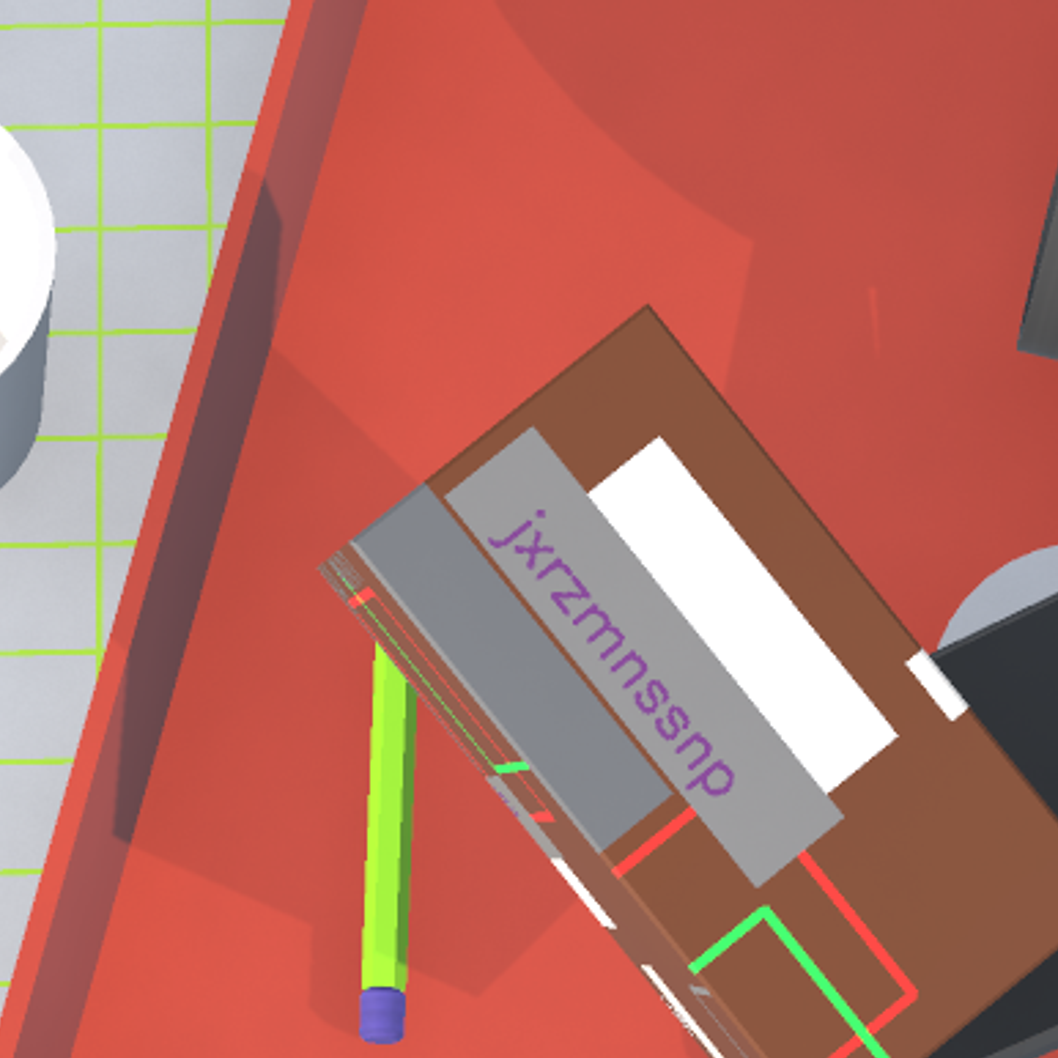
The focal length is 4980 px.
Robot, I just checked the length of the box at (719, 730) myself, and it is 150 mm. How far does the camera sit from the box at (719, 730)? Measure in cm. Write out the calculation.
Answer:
True size = 15.0 cm (given)
Edges: (483, 437), (958, 1030)
Size in pixels = √((958 - 483)² + (1030 - 437)²) = 760 px
Depth = focal length · true size / size in pixels = 4980 · 15.0 / 760 = 98.3 cm
